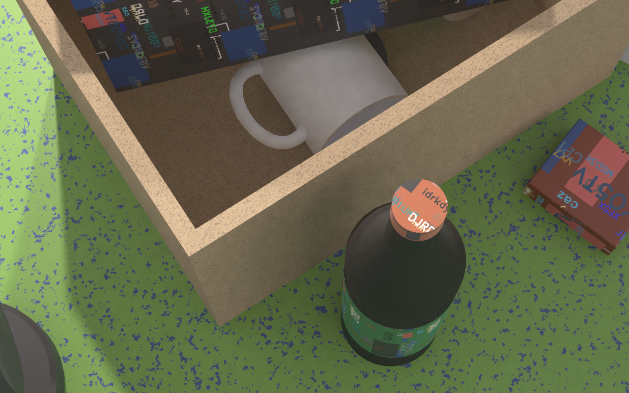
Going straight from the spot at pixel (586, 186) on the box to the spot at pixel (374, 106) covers 6.9 inches.
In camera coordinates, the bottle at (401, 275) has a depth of 27.7 inches.
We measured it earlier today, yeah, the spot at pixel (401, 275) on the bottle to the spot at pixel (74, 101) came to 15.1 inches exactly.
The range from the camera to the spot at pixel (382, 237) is 27.7 inches.
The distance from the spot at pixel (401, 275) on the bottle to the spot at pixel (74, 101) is 15.1 inches.
